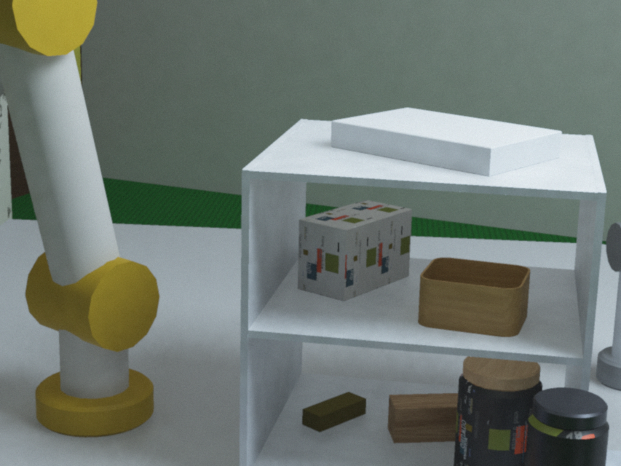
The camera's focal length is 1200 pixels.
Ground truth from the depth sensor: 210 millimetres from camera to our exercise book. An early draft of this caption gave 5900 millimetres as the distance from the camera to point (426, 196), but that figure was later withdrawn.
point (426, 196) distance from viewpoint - 4717 millimetres
